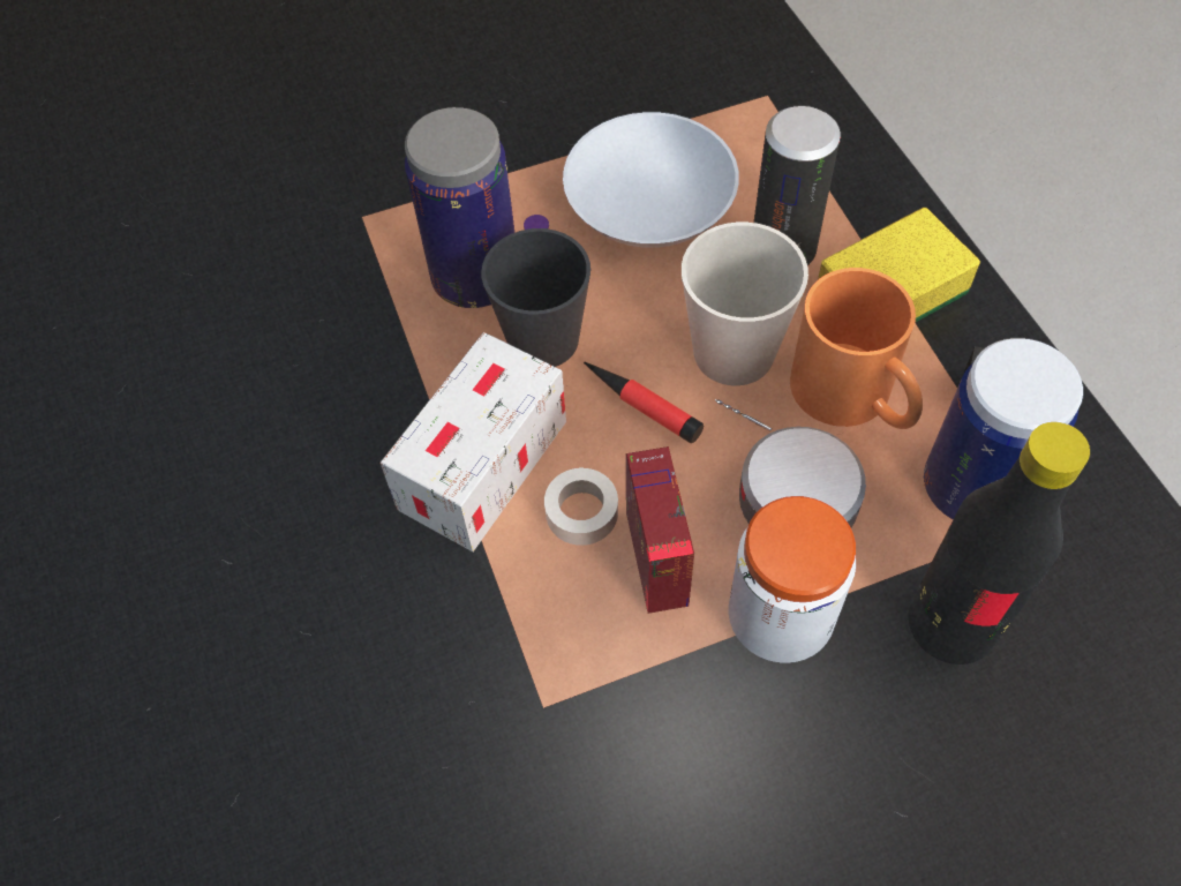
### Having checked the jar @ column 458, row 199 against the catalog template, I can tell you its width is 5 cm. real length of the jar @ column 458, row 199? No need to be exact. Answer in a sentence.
The span of the jar @ column 458, row 199 along its longest direction is 12 cm.

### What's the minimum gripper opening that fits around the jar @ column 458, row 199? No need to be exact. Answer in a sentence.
The jar @ column 458, row 199 has a width of 5 cm.

